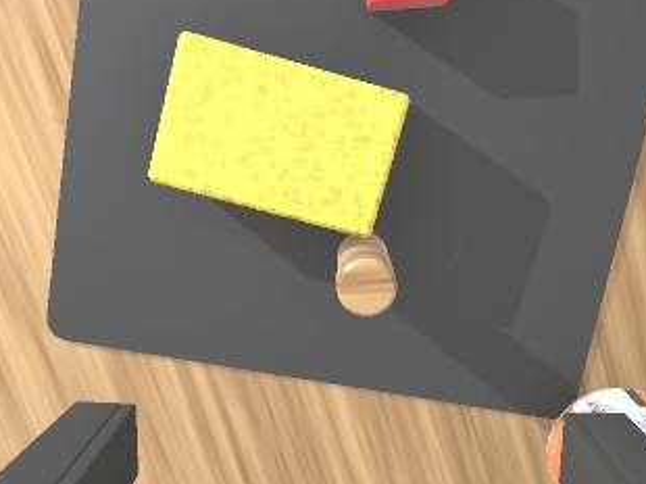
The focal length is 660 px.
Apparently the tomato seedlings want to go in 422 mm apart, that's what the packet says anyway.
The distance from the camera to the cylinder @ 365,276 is 254 mm.
